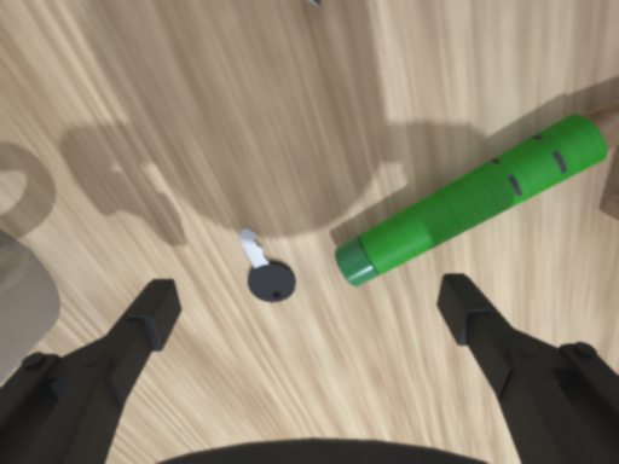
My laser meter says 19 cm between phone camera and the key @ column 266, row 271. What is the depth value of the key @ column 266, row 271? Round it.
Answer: Seen from the camera, the key @ column 266, row 271 lies at a depth of 19 cm.
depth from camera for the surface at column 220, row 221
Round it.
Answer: The range from the camera to the surface at column 220, row 221 is 18 cm.
